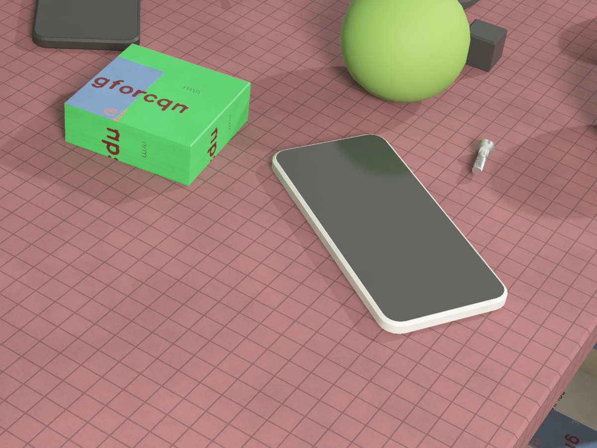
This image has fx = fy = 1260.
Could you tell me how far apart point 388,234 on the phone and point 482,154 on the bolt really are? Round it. Around 10 cm, point to point.
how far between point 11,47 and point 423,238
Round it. Roughly 30 cm in a straight line.
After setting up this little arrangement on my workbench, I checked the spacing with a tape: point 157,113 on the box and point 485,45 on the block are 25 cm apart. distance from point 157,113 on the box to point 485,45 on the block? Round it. I get 25 cm.
